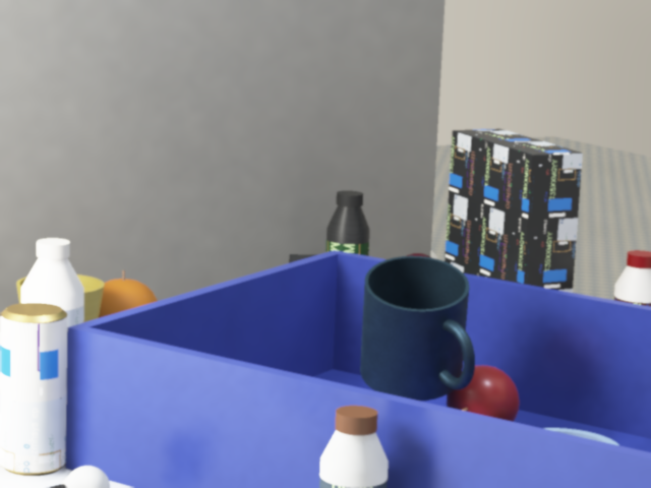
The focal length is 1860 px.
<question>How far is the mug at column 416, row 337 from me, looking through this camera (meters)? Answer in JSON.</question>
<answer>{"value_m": 1.56}</answer>
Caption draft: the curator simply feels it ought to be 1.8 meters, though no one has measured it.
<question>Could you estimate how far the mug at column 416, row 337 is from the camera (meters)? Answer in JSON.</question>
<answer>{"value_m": 1.56}</answer>
